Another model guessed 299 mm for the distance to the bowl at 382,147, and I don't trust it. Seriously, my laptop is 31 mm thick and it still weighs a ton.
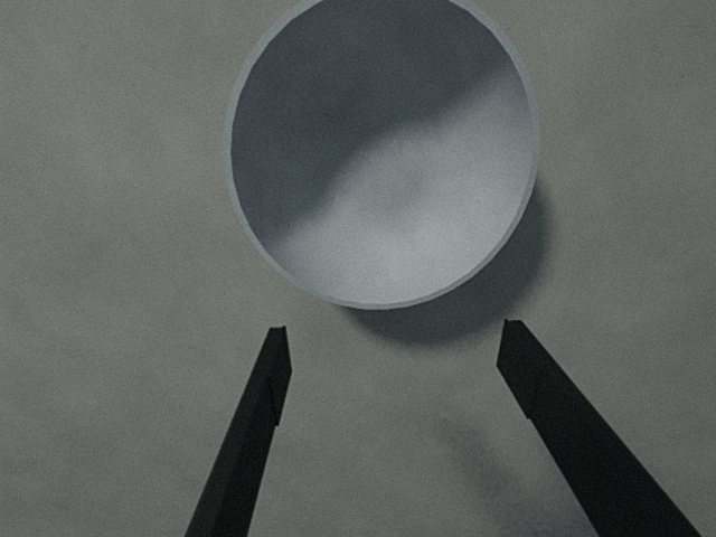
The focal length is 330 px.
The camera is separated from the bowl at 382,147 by 163 mm.
